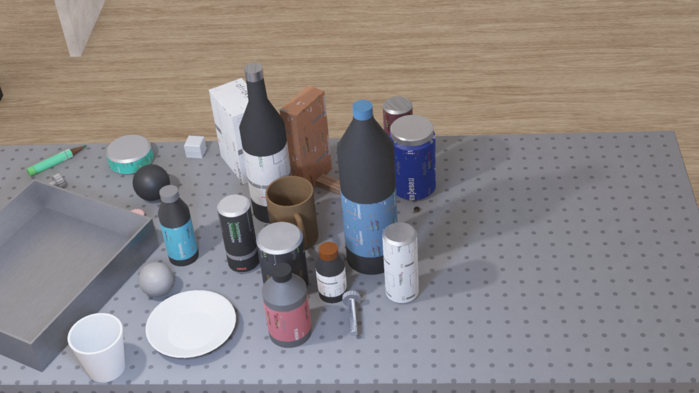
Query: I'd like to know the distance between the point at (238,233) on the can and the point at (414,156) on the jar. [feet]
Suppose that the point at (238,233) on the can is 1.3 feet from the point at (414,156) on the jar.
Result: 1.3 feet
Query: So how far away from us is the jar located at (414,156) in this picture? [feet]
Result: 6.9 feet
